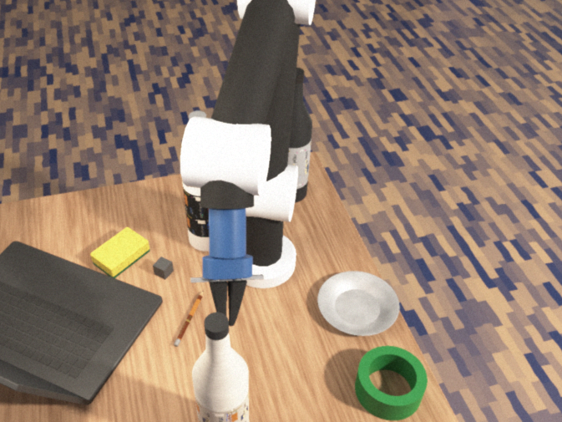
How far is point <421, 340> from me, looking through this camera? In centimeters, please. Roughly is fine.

181

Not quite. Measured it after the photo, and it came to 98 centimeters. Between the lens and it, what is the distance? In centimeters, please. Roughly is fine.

98

